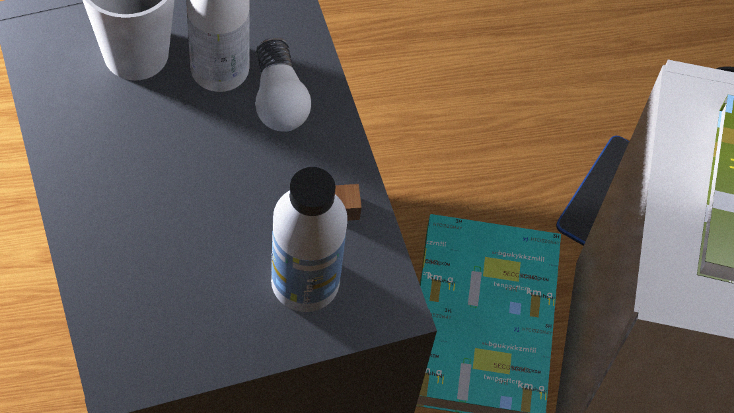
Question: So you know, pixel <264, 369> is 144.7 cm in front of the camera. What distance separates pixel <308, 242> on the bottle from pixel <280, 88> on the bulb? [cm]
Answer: About 23.3 cm

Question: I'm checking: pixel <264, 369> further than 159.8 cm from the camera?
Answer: No

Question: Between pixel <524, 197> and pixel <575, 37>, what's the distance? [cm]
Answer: About 29.8 cm

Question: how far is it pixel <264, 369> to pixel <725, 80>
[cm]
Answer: About 64 cm

